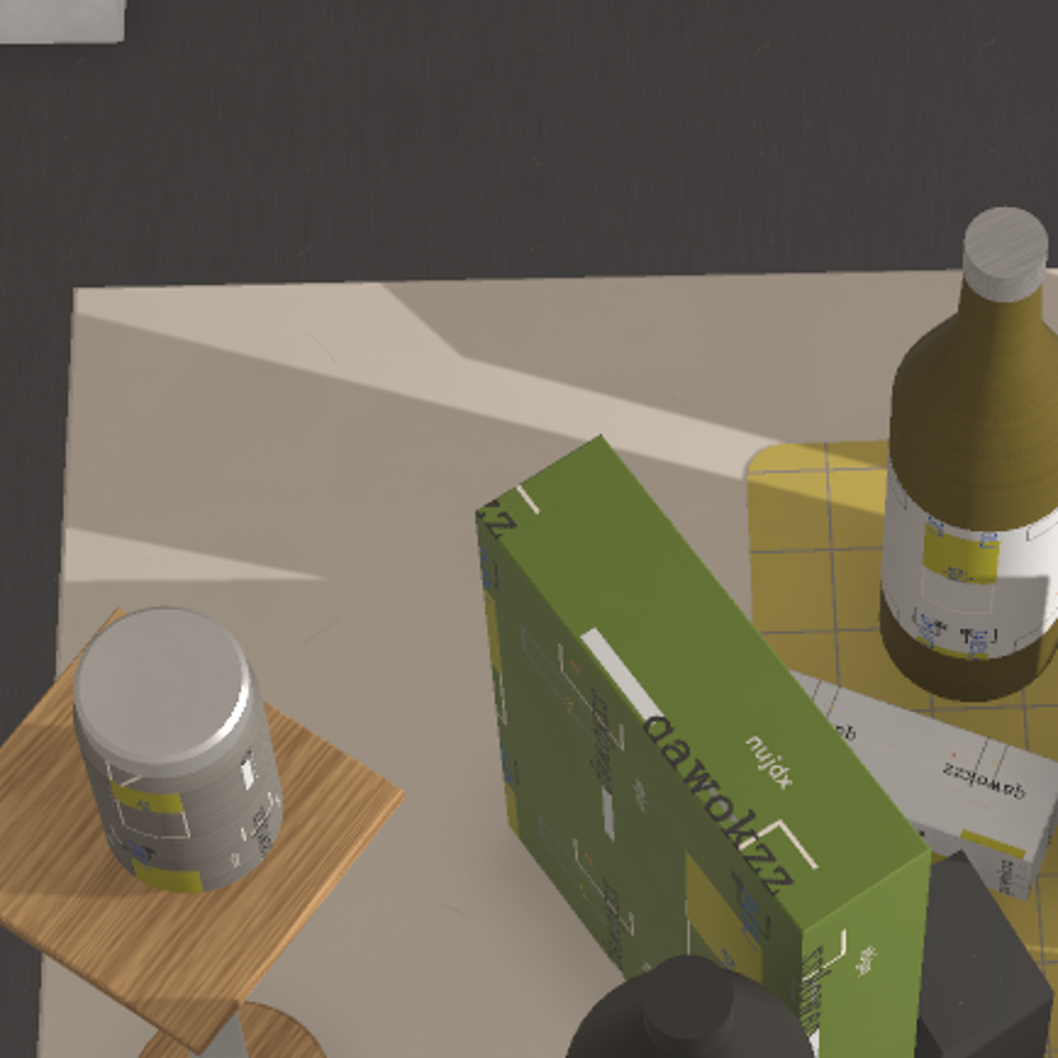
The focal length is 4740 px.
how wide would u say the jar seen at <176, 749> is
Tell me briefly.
Roughly 0.06m.
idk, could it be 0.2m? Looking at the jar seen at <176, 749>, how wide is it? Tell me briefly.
Probably around 0.06m.
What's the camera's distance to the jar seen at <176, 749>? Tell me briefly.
Somewhere near 1.52m.
